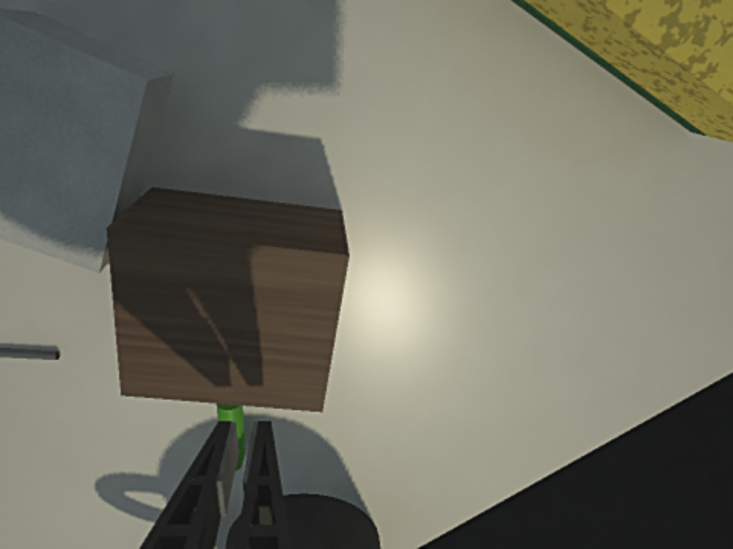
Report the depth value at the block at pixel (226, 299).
Estimated at 116 mm.

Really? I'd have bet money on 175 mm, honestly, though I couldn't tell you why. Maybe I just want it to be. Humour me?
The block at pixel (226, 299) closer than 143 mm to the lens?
Yes

